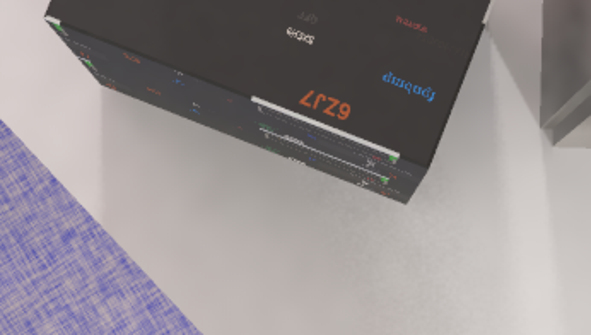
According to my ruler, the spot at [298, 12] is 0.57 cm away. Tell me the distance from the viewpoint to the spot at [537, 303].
0.717 metres

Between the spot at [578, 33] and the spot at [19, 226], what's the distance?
0.878 metres

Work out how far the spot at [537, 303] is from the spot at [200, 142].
0.1 metres

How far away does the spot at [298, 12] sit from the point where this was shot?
About 0.57 metres, going by the photo. Is 0.57 cm a typo?

